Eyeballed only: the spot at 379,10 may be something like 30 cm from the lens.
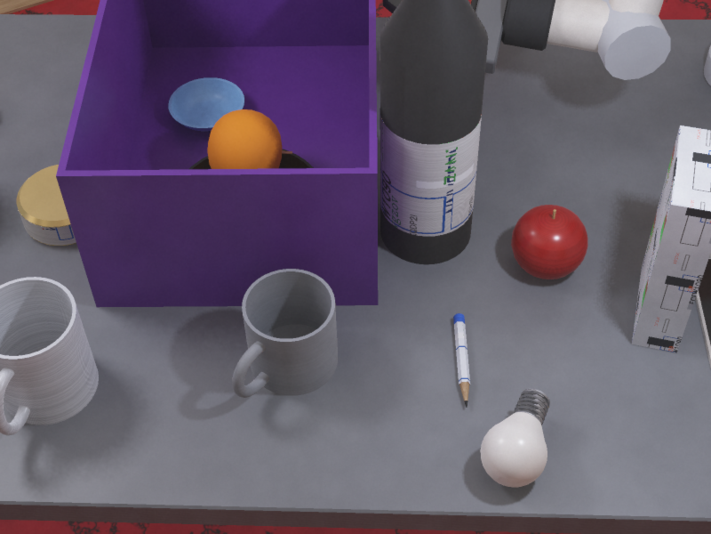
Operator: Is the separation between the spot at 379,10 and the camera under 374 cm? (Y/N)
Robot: Y
